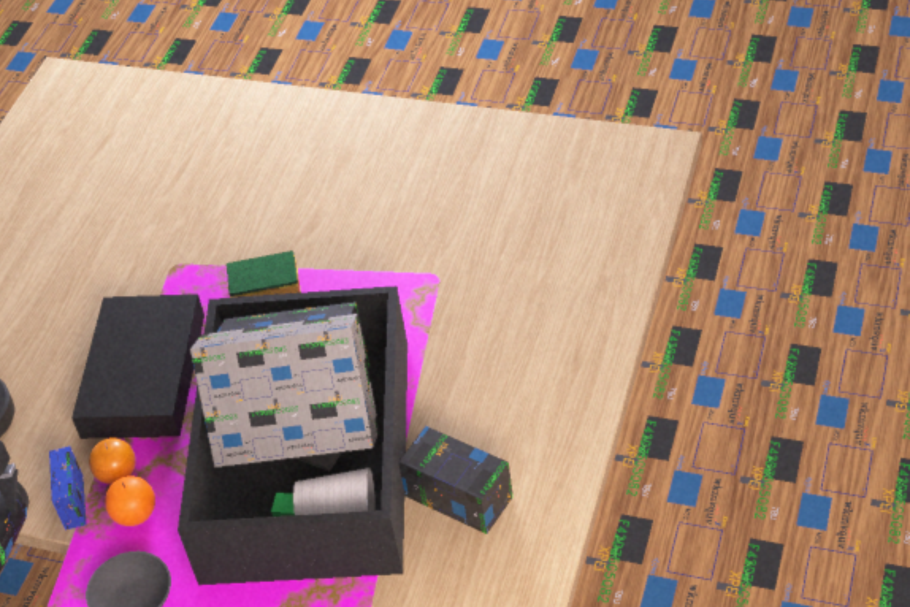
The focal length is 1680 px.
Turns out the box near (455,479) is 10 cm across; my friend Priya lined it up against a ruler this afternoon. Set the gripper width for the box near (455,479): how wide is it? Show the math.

Physical size = 10.0 cm, as given
So the width is 10.0 cm.
